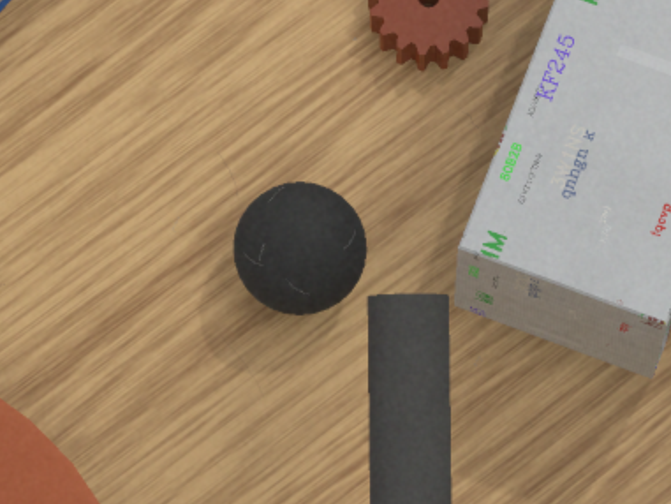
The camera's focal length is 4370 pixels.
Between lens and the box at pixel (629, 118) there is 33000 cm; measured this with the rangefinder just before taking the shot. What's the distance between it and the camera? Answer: It looks closer to 125.5 cm, so I'd double-check that 33000 cm.
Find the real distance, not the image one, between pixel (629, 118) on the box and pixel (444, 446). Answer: It comes to 13.6 cm.
